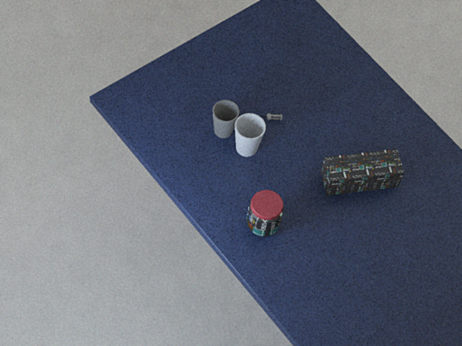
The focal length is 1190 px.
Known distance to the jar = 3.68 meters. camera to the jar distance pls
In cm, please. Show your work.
Distance from the camera ≈ 368.0 cm (from the question)
Answer: 368.0 cm
